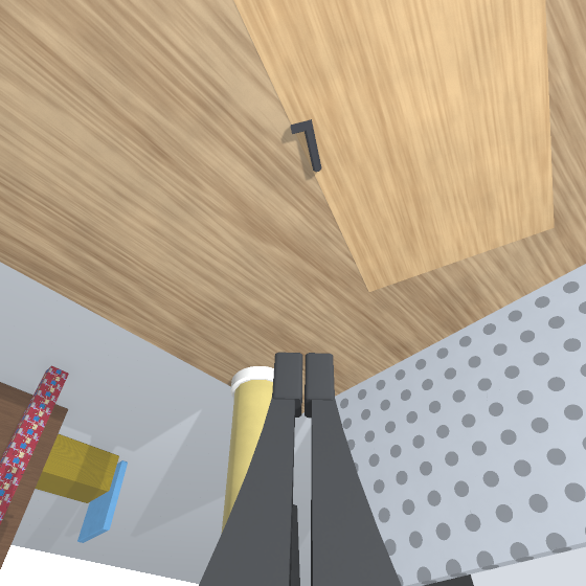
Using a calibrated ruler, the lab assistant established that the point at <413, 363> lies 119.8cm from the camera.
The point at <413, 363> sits 119.8cm from the camera.
